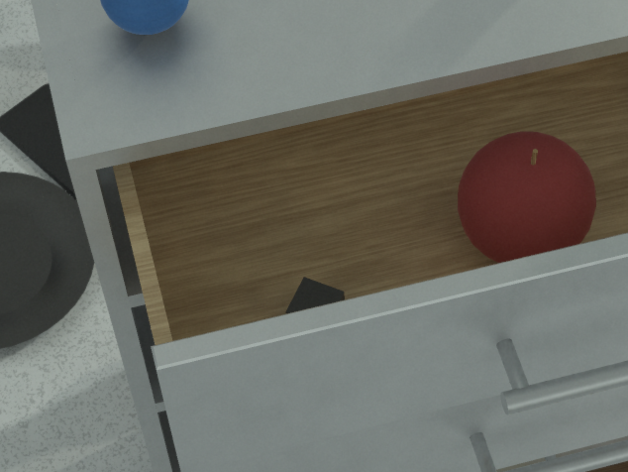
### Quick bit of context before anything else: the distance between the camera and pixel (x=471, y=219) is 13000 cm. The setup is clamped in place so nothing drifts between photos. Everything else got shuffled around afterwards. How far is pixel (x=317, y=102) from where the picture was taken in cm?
Roughly 68.2 cm from the viewpoint.

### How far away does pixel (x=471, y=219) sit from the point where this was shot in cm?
It looks closer to 74.3 cm, so I'd double-check that 13000 cm.

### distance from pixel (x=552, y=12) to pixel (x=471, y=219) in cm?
The distance is about 11 cm.

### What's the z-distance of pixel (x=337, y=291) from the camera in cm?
Maybe 74.4 cm.

